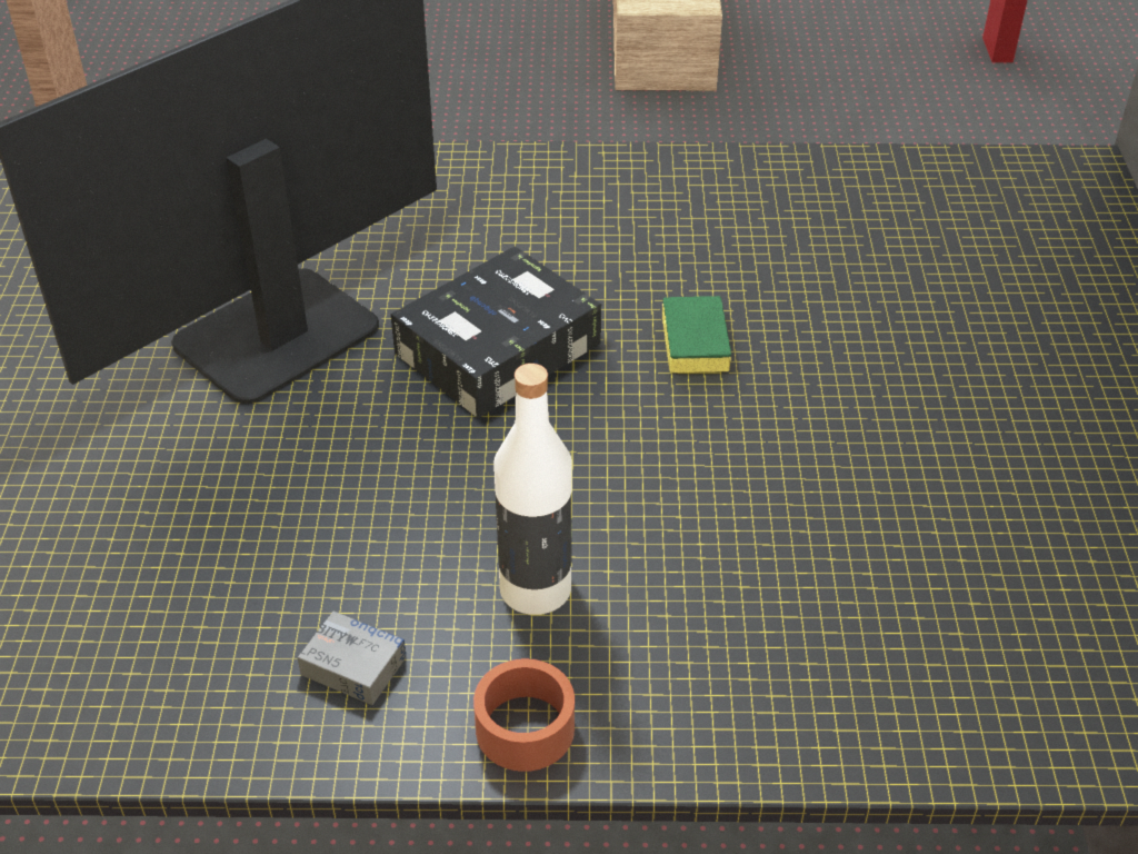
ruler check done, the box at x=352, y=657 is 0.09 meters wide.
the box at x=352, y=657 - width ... 0.09 meters.
